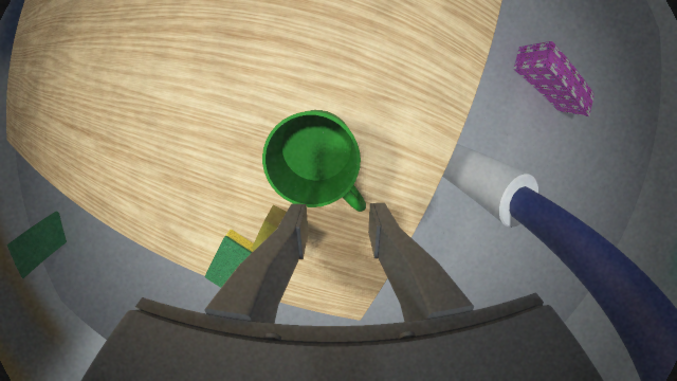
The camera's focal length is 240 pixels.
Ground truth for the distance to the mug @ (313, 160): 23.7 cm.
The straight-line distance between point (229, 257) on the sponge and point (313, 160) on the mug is 15.7 cm.
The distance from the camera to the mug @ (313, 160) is 23.7 cm.
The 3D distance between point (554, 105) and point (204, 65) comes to 158.6 cm.
